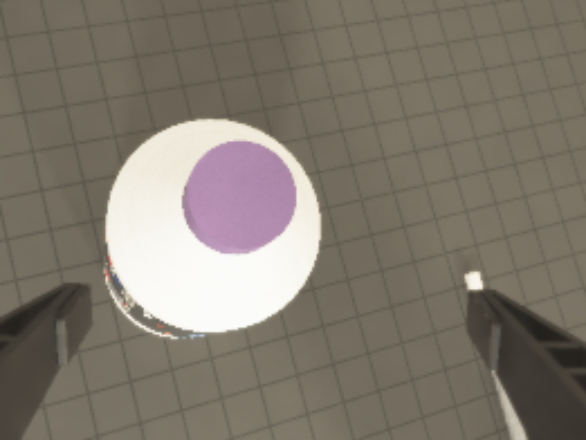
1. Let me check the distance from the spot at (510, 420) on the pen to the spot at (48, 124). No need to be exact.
26 cm
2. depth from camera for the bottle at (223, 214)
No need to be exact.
20 cm
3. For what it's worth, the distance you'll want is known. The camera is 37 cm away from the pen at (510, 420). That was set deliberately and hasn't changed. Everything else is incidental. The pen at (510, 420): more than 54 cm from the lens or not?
no
